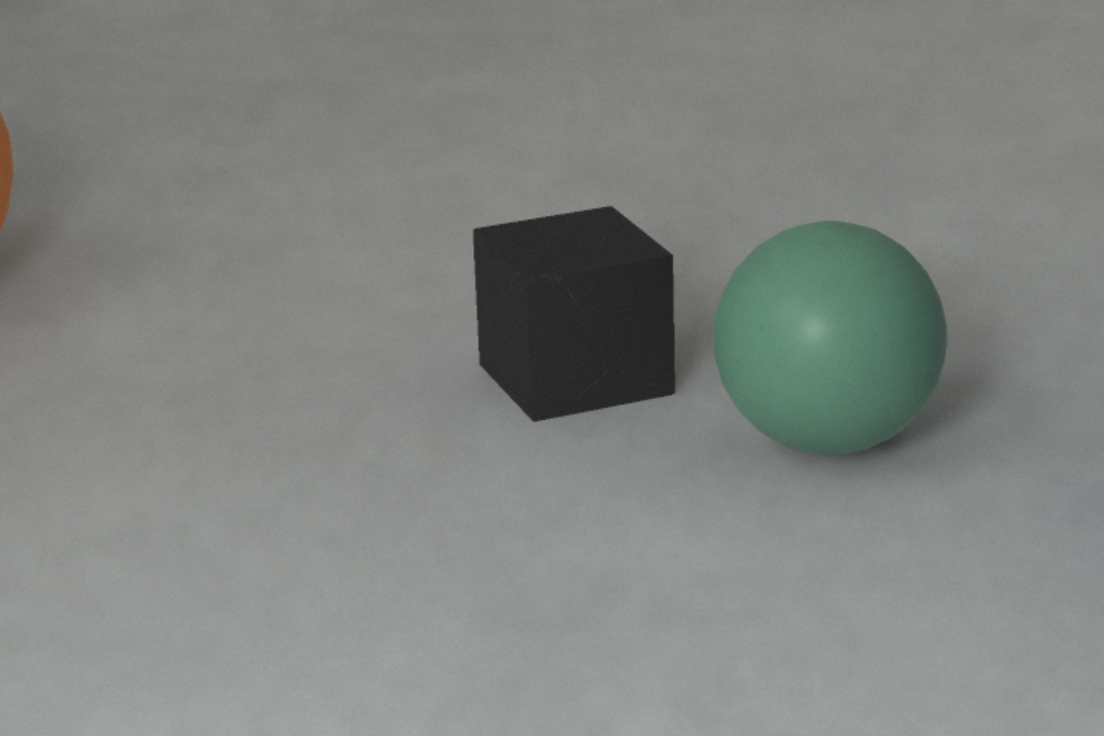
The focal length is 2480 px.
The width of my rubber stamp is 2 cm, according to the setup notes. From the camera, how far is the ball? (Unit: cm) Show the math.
Real size ≈ 4.8 cm
Edges: (748, 420), (911, 256)
Apparent size = √((911 − 748)² + (420 − 256)²) = 231 px
Depth = focal length × real size / apparent size = 2480 × 4.8 / 231 = 51.5 cm
